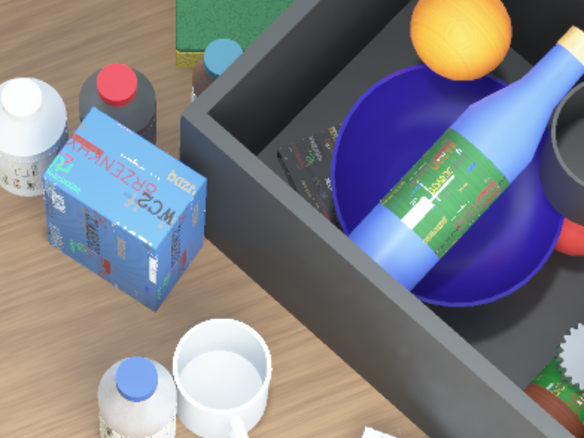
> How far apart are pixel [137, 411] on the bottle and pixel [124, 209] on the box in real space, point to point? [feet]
0.5 ft
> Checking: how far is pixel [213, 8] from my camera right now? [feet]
7.1 ft
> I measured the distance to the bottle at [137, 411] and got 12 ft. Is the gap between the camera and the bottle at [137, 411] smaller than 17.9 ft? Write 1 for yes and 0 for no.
1
